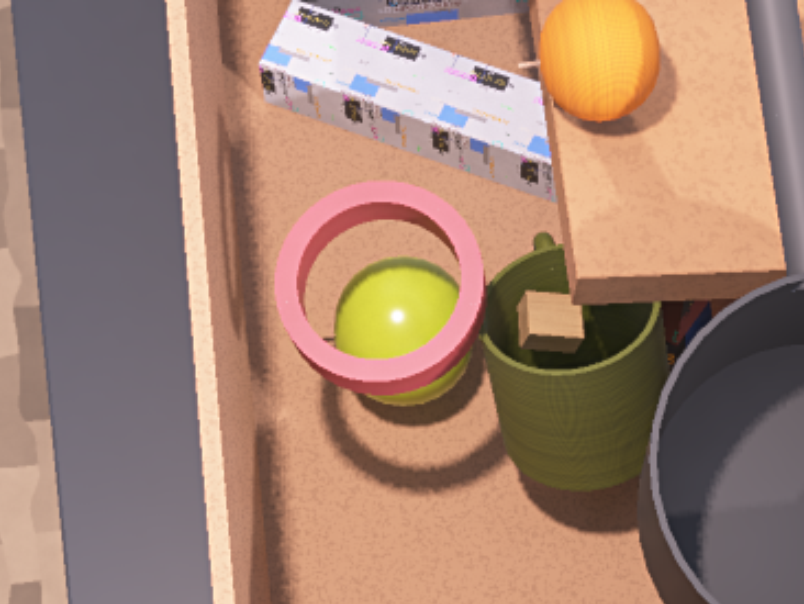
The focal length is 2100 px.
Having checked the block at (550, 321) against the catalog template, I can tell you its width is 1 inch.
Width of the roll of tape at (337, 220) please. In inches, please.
about 3.2 inches
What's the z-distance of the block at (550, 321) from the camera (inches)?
about 33.6 inches
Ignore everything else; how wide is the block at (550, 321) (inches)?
1 inch
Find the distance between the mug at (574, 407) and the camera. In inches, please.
about 32.5 inches
